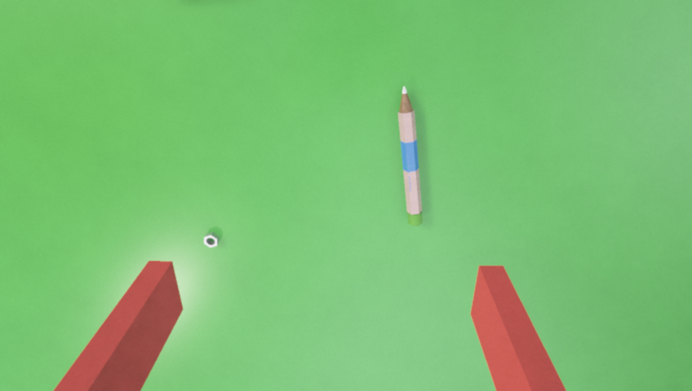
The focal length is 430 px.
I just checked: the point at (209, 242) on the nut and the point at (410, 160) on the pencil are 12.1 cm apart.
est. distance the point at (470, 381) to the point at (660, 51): 21.9 cm.
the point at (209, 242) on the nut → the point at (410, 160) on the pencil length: 12.1 cm.
